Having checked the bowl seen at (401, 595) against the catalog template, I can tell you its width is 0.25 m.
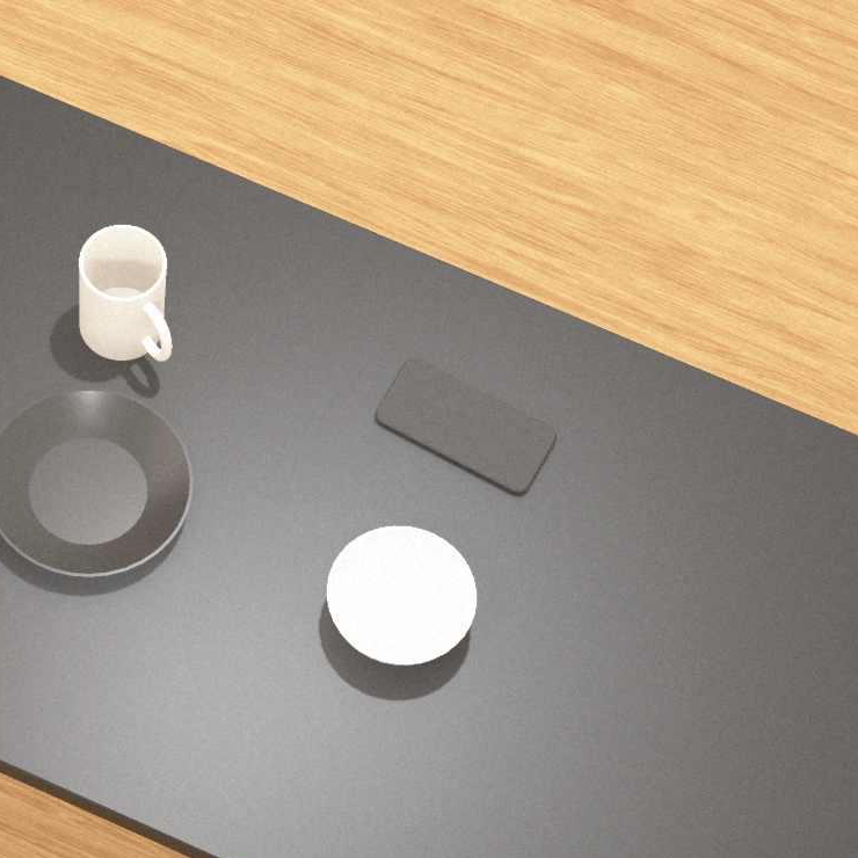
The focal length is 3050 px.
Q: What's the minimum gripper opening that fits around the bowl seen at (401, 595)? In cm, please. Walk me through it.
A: True span ≈ 25.0 cm (from the question)
There's nothing to calculate: the width is 25.0 cm.
